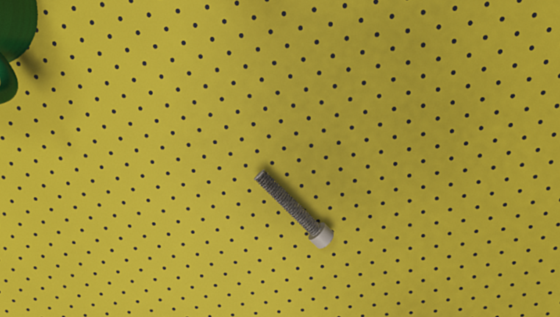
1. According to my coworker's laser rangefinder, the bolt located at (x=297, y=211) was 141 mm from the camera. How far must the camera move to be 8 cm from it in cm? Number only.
6.1
